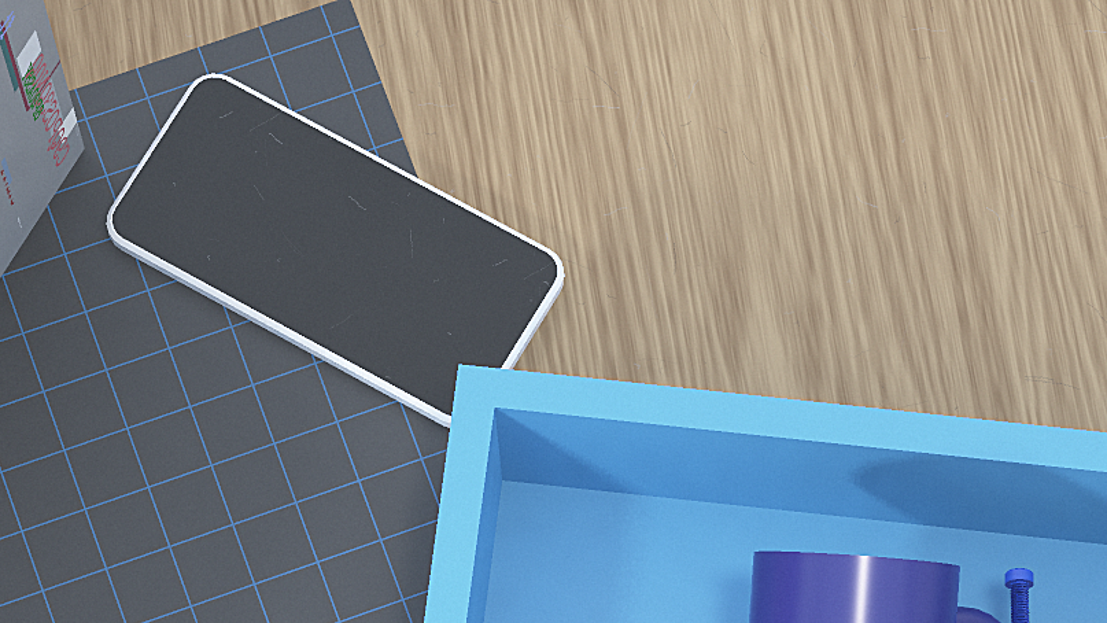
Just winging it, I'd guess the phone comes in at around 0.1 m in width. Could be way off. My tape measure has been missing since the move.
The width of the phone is 0.07 m.
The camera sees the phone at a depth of 1.86 m.
